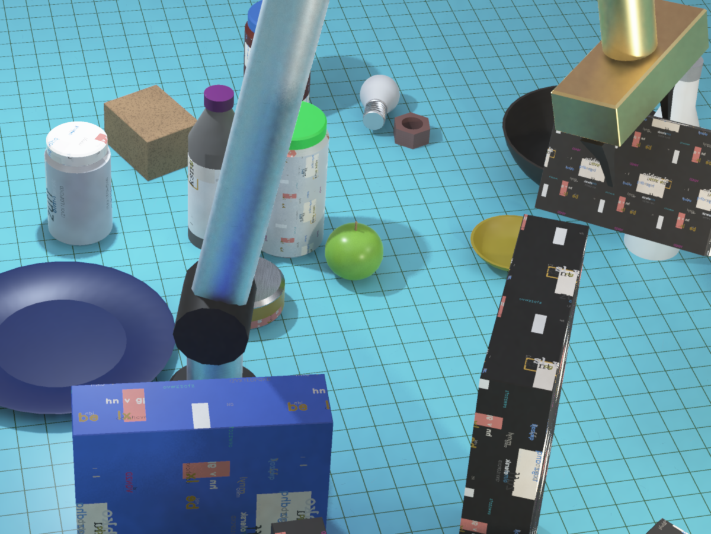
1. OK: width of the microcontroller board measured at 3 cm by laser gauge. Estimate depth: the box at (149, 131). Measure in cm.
The camera is separated from the box at (149, 131) by 203 cm.
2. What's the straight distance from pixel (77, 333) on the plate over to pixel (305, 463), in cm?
The direct distance between pixel (77, 333) on the plate and pixel (305, 463) works out to 37 cm.
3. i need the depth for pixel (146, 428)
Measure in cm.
The z-distance from the camera to pixel (146, 428) is 151 cm.
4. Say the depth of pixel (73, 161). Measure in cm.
The depth at pixel (73, 161) is 188 cm.
